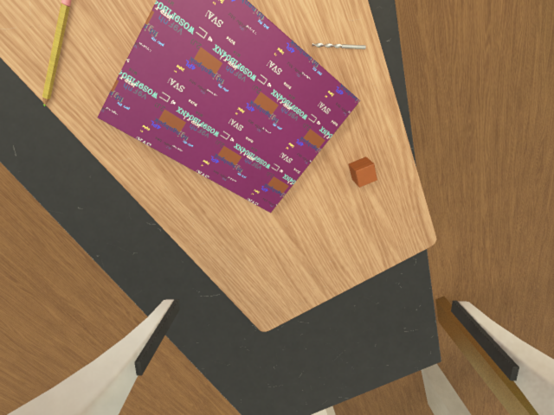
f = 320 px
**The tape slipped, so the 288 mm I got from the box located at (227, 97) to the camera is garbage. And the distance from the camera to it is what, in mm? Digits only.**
364

